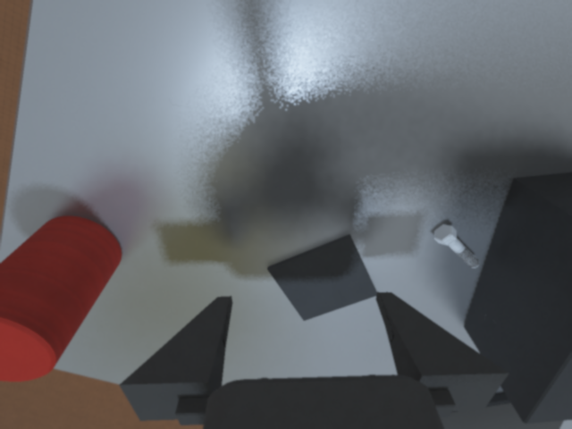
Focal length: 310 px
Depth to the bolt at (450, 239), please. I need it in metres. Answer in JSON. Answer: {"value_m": 0.155}
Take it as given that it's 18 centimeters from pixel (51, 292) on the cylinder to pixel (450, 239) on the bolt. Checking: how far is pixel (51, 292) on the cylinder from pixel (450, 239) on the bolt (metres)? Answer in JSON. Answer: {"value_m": 0.18}
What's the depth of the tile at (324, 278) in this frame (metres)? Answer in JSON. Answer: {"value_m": 0.178}
